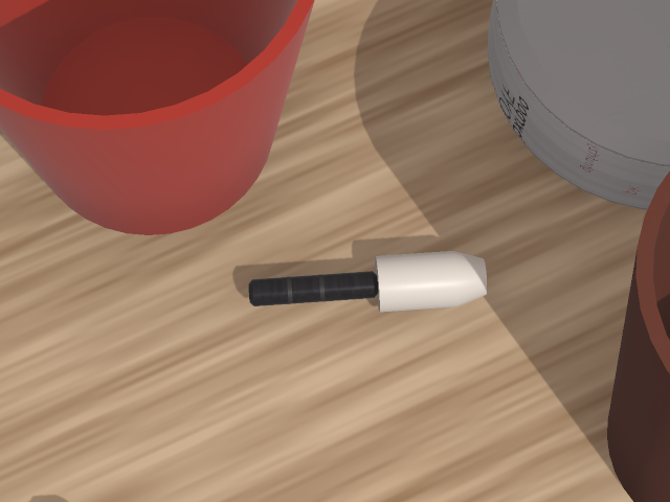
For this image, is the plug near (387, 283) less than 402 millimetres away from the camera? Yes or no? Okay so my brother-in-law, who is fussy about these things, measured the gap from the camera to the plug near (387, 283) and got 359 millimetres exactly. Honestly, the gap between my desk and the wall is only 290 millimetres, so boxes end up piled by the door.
Yes.
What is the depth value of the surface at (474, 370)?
Approximately 364 millimetres.
